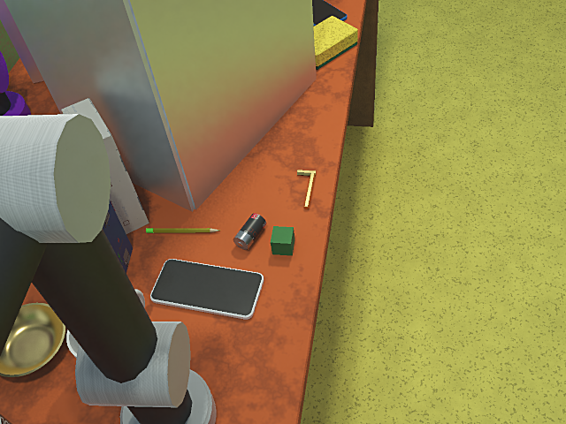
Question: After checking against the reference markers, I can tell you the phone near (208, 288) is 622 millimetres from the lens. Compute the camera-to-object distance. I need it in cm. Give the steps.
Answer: Distance from the camera = 62.2 cm (given)
No estimate is needed, so the answer is 62.2 cm.
